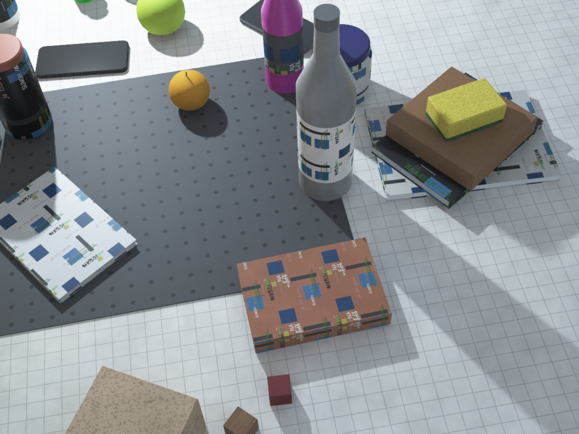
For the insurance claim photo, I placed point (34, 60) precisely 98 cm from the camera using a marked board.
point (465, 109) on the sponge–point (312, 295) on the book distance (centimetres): 24.7
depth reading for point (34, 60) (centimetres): 98
